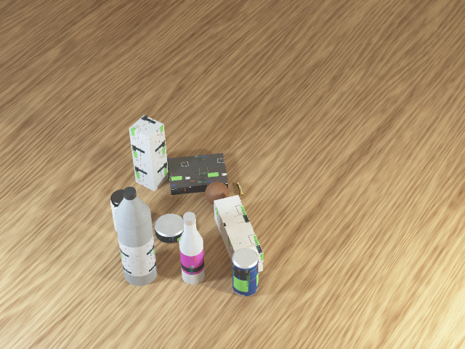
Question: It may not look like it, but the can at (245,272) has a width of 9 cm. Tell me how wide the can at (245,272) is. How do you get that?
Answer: Real size = 9.0 cm (given)
So the width is 9.0 cm.
